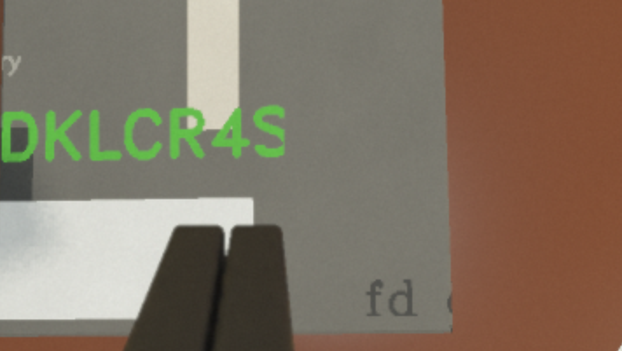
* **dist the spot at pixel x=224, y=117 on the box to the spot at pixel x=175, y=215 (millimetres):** 25
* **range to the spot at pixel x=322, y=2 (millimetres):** 189
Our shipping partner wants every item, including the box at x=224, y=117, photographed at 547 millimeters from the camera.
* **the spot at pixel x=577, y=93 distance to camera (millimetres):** 250
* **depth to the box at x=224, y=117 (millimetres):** 188
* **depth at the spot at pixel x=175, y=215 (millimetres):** 186
